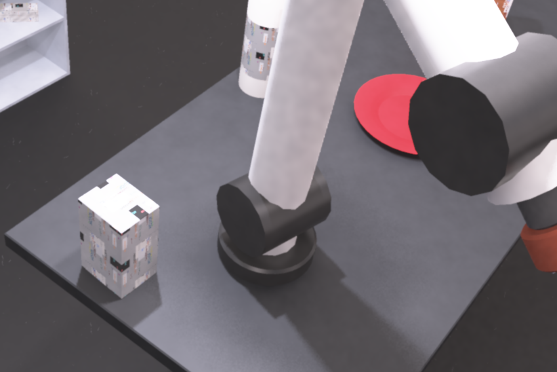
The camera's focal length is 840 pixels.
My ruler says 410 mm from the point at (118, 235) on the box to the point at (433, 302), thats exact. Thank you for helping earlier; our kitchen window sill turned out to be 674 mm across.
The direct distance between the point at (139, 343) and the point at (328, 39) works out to 434 mm.
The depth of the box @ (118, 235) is 929 mm.
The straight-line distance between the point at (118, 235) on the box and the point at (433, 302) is 410 mm.
